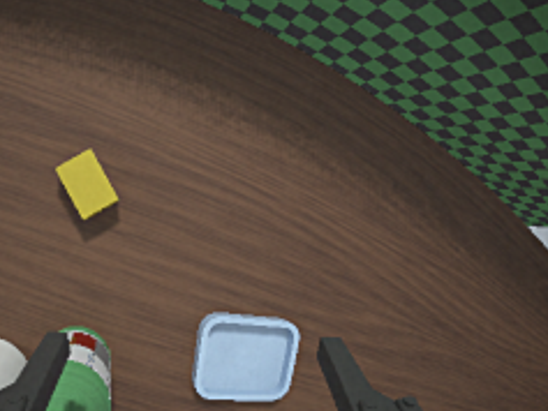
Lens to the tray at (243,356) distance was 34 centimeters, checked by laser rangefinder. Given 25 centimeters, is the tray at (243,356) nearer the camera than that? no
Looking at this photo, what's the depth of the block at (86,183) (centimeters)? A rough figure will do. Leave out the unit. 28
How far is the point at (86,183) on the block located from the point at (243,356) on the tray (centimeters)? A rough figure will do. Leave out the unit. 21
